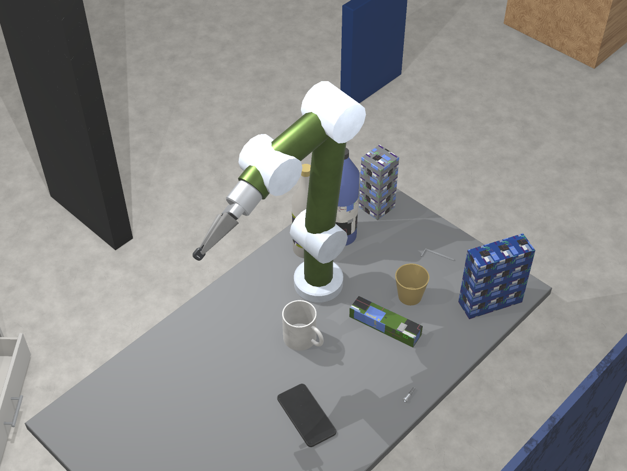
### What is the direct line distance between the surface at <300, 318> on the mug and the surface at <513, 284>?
0.54 m.

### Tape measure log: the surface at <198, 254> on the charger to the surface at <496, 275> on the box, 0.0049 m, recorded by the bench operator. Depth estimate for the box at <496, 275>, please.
2.33 m.

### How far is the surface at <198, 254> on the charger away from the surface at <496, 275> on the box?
It looks closer to 0.75 m, so I'd double-check that 0.0049 m.

